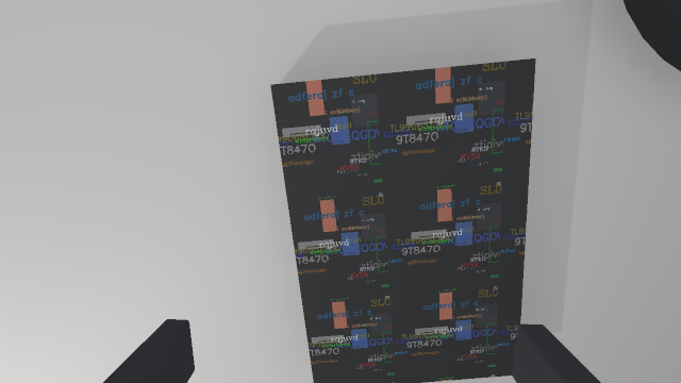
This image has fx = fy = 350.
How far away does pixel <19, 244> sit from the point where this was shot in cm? 22.5
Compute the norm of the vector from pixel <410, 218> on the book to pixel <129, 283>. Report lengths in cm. 19
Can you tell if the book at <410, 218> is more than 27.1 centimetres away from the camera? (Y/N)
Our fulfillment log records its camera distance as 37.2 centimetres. Y
